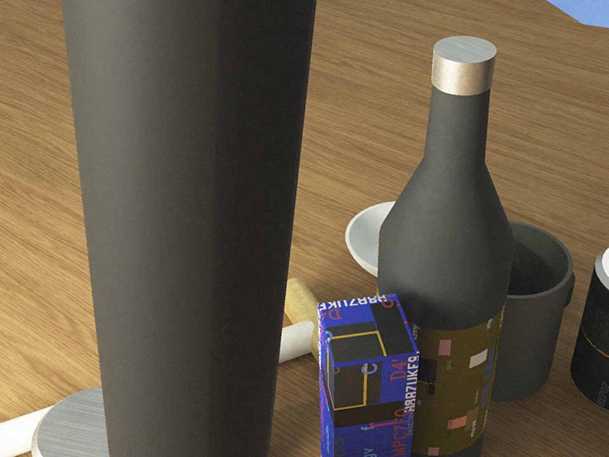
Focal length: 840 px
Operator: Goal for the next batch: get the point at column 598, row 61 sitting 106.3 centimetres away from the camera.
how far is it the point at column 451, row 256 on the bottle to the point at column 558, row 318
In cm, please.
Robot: about 18.4 centimetres
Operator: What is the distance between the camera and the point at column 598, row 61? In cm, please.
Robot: about 105 centimetres
